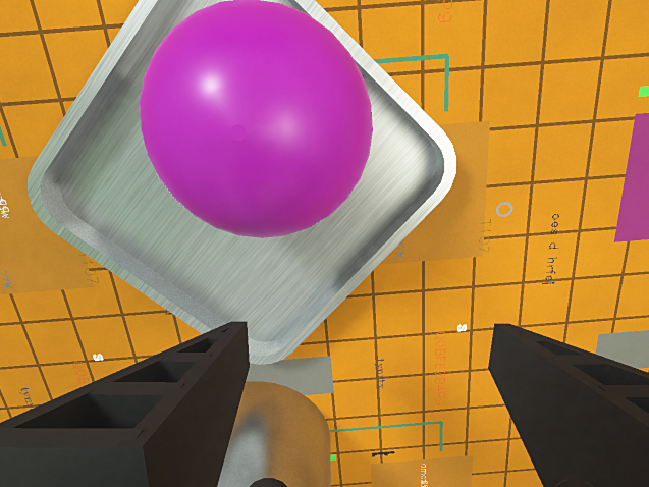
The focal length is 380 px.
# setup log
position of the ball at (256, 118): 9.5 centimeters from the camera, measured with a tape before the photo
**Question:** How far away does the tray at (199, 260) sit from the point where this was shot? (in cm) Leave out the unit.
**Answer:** 18.8

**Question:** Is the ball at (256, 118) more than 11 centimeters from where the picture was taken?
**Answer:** No

